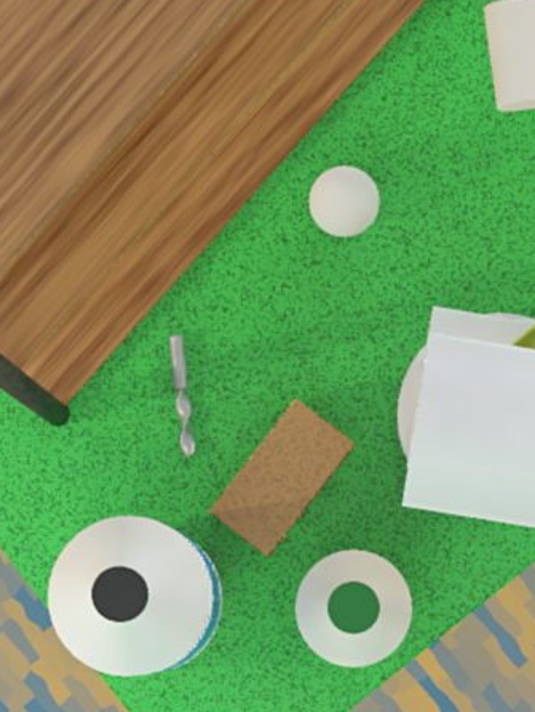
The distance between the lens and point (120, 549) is 6.7 feet.
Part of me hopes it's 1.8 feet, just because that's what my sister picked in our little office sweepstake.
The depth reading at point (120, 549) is 6.7 feet.
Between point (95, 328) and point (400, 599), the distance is 0.9 feet.
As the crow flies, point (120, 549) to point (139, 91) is 1.4 feet.
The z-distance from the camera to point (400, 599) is 7.2 feet.
